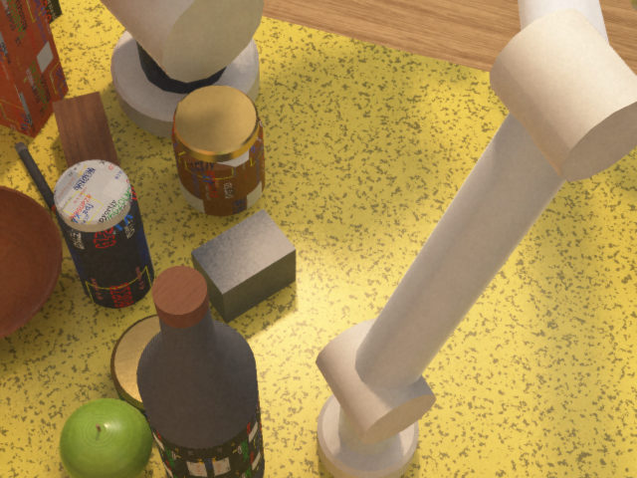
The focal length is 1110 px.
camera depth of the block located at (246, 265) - 892 mm.
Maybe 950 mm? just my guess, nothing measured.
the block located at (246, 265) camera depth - 892 mm.
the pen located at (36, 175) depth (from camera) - 986 mm.
